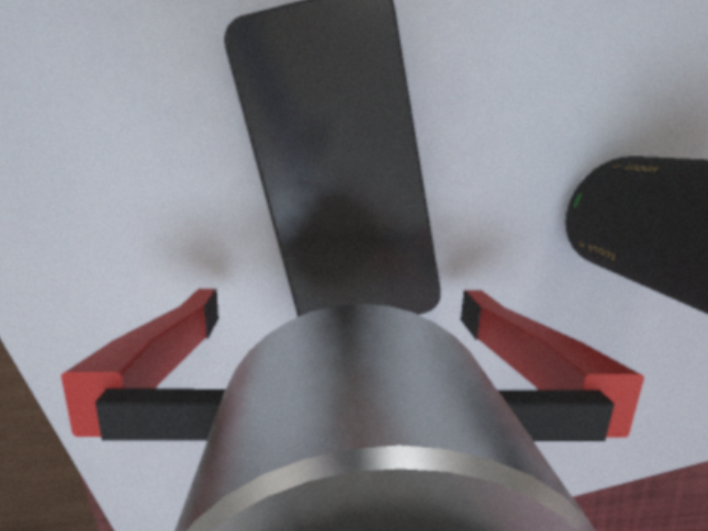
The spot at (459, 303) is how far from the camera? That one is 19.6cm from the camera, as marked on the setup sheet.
19.6cm

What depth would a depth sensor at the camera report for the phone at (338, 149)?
15.5cm

